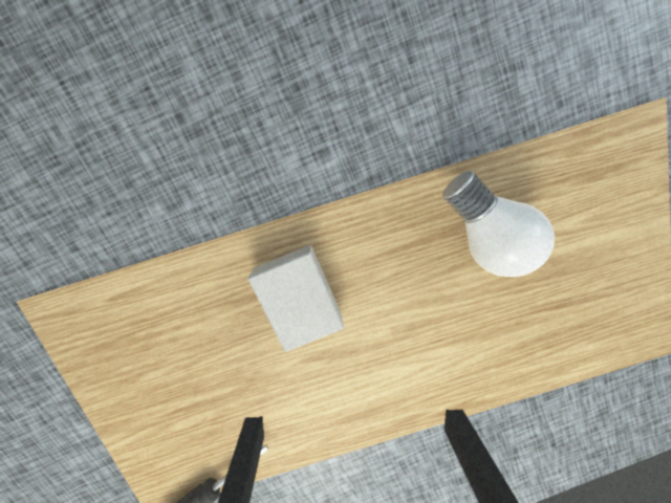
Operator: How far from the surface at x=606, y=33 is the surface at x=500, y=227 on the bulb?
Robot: 7 inches.
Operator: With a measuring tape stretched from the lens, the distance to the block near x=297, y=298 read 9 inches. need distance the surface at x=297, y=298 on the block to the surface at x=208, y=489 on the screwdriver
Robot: 8 inches.
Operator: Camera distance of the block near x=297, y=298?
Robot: 9 inches.
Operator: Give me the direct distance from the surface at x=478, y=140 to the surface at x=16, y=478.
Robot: 20 inches.
